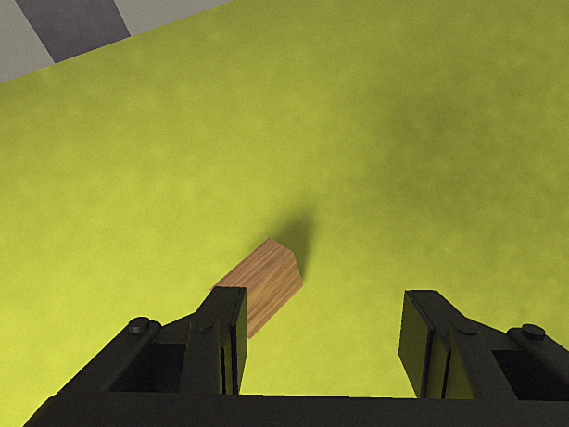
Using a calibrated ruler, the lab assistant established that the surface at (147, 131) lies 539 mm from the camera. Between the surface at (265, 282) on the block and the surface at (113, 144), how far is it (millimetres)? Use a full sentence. In the real scene, the surface at (265, 282) on the block and the surface at (113, 144) are separated by 394 mm, point to point.
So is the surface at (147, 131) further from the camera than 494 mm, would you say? yes
